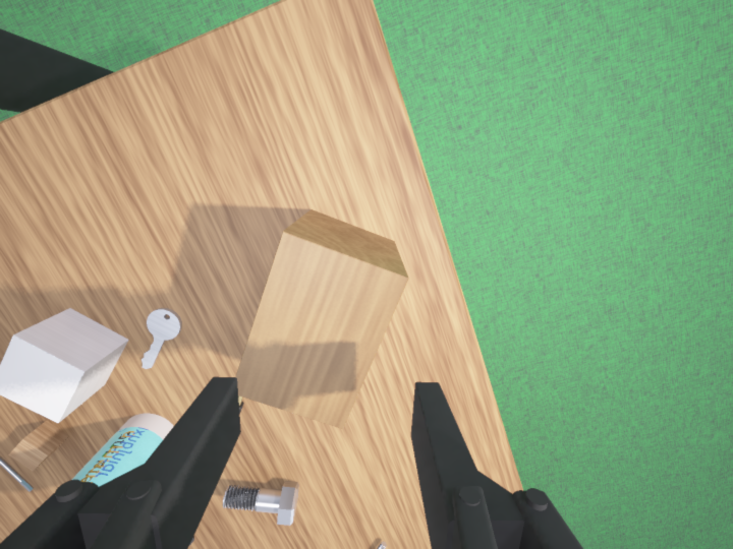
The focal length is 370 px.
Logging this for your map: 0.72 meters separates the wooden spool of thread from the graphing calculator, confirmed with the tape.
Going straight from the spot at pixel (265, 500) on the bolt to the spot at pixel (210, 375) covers 0.102 meters.
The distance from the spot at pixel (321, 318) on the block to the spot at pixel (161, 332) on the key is 0.15 meters.
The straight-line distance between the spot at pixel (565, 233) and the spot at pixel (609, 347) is 0.365 meters.
